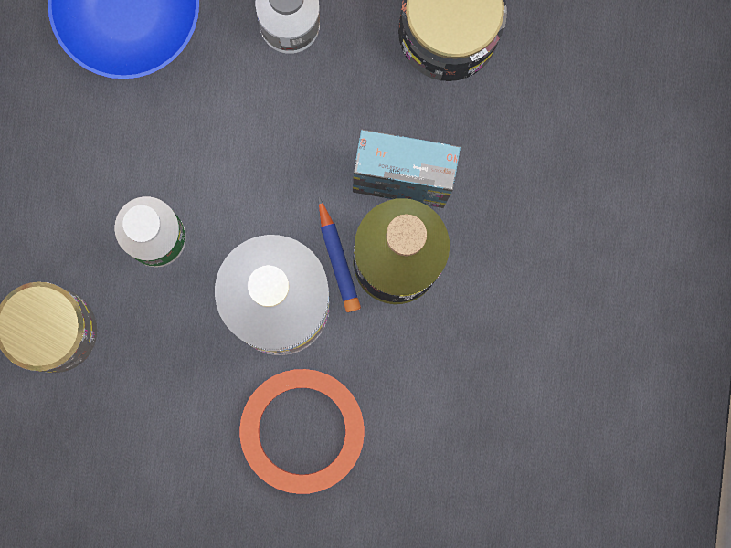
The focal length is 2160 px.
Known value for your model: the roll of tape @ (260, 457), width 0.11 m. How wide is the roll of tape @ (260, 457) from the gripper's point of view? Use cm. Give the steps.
Real size = 11.0 cm (your figure)
No estimate is needed, so the answer is 11.0 cm.
